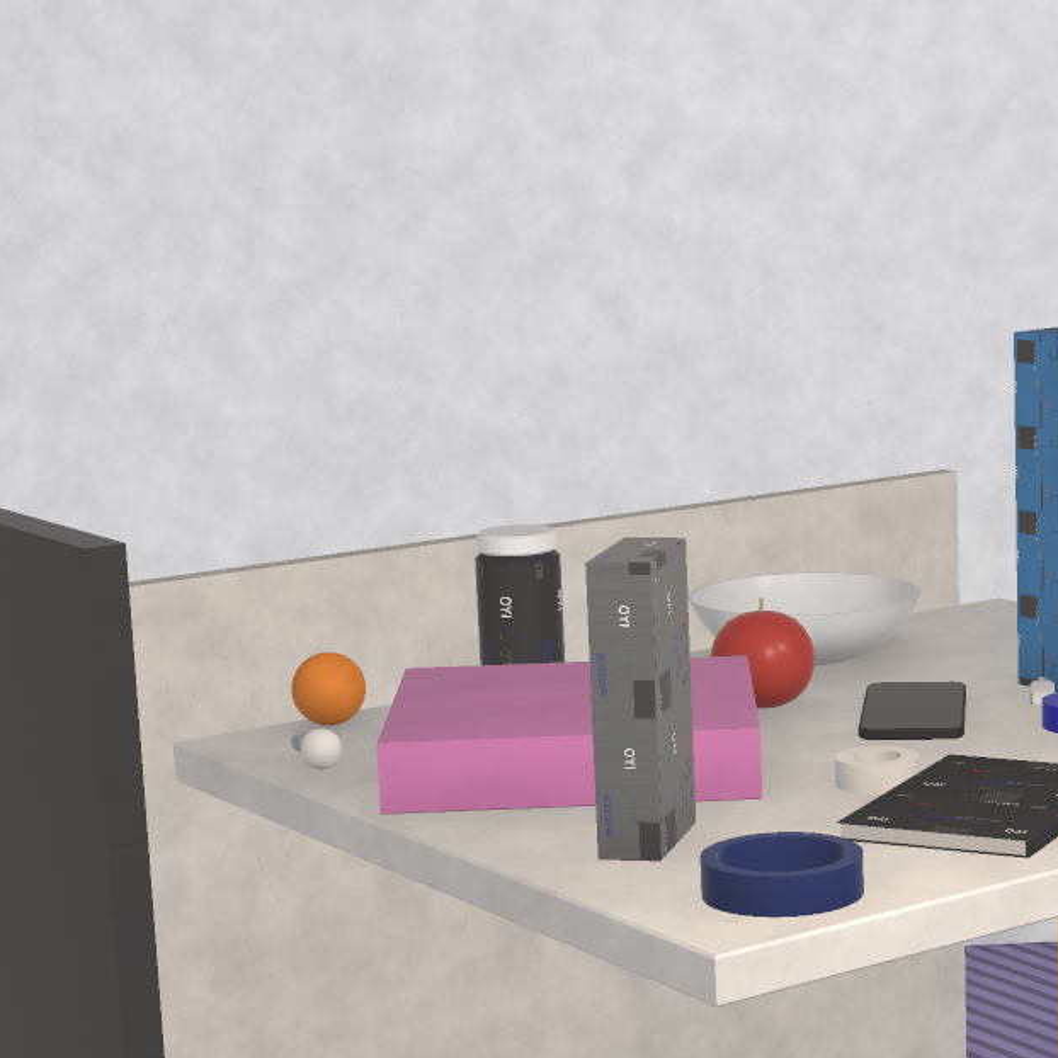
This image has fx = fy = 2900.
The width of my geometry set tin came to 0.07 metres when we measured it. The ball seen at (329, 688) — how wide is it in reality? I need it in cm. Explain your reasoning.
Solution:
Depth ≈ 211.9 cm
Opposite edges: (303, 713), (353, 663)
Size in pixels = √((353 − 303)² + (713 − 663)²) = 71 px
Physical size = depth × size in pixels / focal length = 211.9 × 71 / 2900 = 5.2 cm
